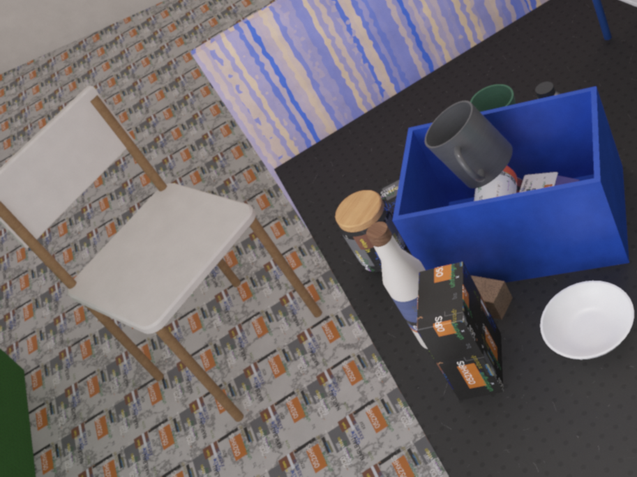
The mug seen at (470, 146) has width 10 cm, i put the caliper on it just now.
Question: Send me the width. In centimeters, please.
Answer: That's given as 10 cm.

